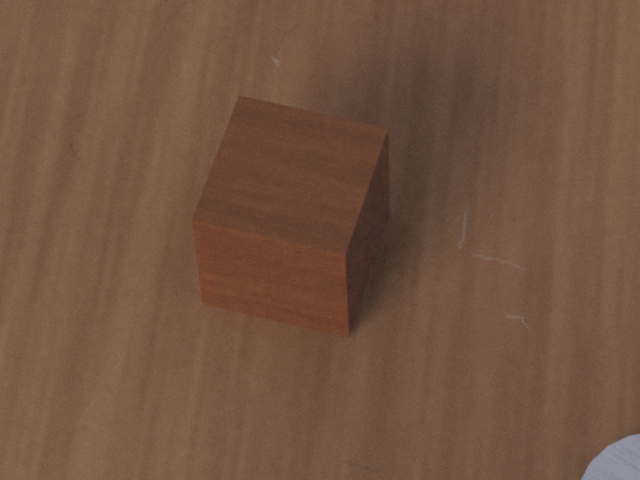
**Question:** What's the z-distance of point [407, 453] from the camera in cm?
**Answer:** approx. 44 centimetres

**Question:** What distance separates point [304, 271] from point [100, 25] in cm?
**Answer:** approx. 8 centimetres

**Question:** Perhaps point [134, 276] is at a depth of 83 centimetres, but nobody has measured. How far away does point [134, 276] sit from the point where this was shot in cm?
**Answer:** approx. 46 centimetres

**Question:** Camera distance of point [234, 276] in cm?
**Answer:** approx. 44 centimetres

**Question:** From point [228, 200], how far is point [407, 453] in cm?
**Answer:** approx. 5 centimetres

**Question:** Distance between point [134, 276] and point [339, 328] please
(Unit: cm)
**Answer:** approx. 4 centimetres

